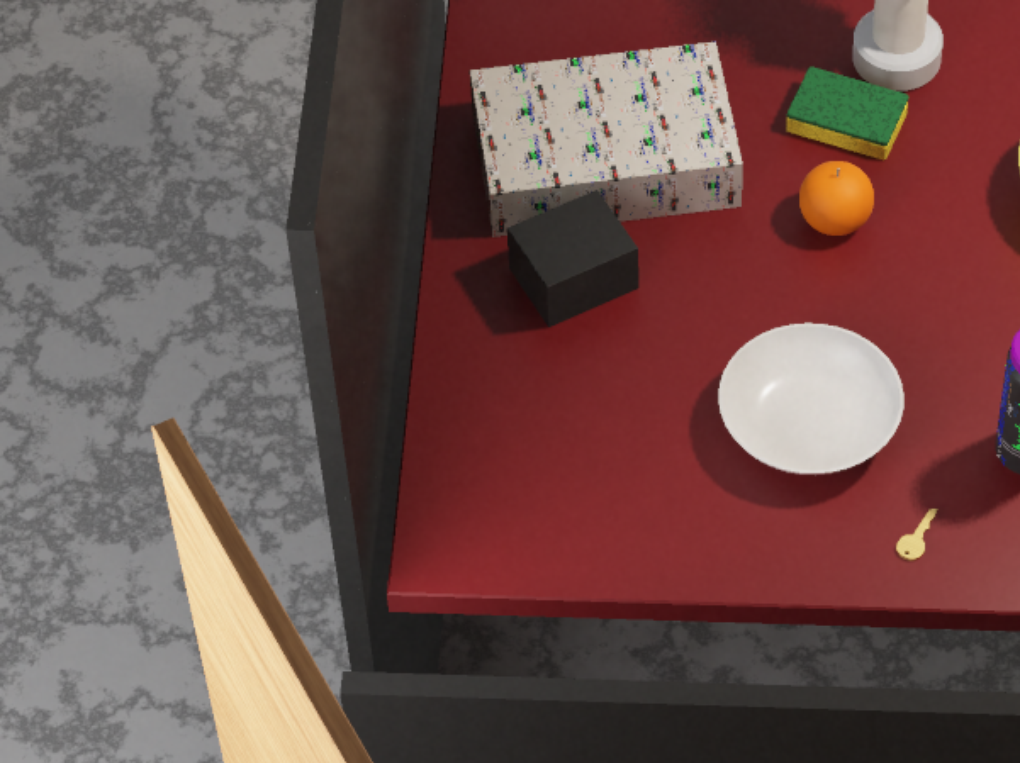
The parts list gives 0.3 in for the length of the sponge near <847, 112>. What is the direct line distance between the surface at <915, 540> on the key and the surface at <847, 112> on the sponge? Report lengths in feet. roughly 1.5 ft
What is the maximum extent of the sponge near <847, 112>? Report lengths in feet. 0.3 in can't be right. It looks like about 0.3 ft.
